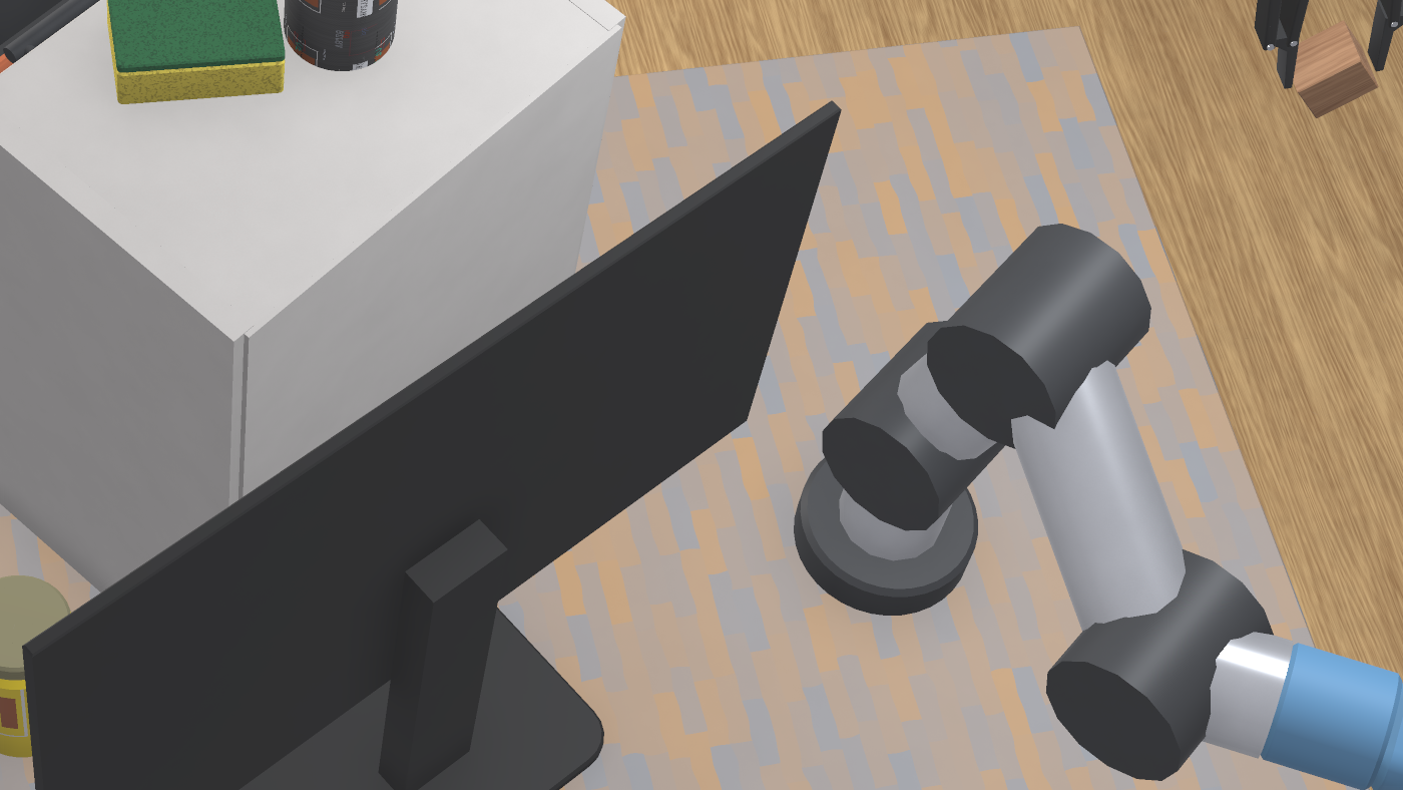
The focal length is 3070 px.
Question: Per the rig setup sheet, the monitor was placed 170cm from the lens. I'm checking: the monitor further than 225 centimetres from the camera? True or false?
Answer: false

